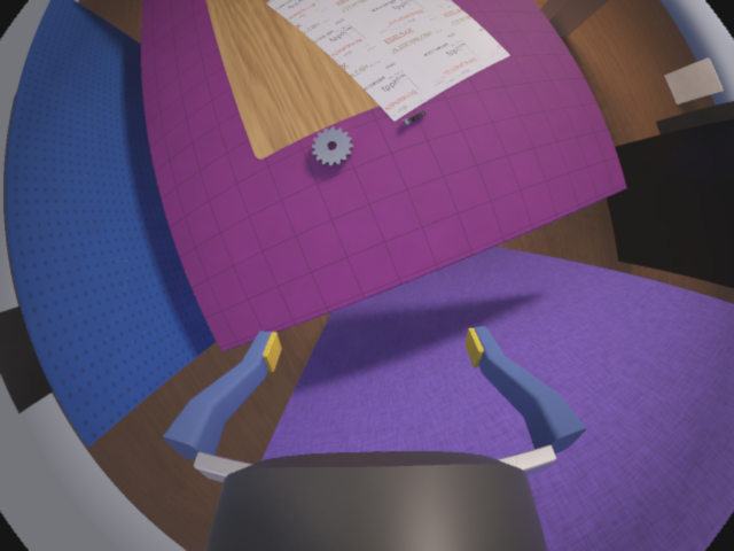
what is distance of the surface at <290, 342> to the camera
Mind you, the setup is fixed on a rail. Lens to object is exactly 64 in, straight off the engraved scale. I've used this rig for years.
64 in.
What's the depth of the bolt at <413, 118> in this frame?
Around 14.5 in.
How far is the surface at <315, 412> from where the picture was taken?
Around 21.5 in.
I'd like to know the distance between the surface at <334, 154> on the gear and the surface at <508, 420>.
Around 18.5 in.
